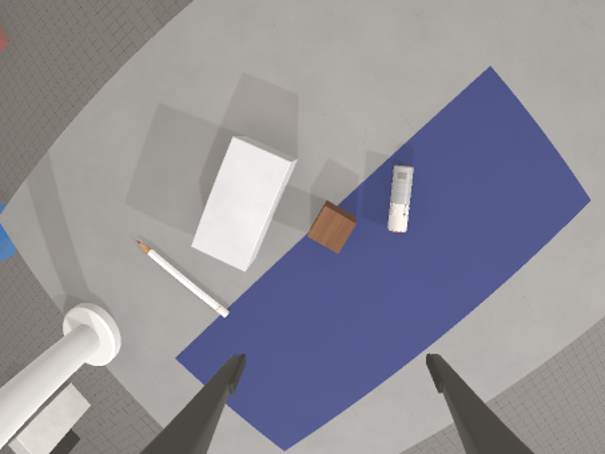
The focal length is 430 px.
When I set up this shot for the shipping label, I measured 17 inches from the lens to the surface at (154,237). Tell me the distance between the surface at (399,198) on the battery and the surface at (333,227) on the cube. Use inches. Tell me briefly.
3 inches
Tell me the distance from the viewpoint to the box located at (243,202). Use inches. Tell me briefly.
The depth is 14 inches.
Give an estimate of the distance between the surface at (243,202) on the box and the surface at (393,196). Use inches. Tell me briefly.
5 inches
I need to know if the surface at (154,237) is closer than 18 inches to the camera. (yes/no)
Yes.
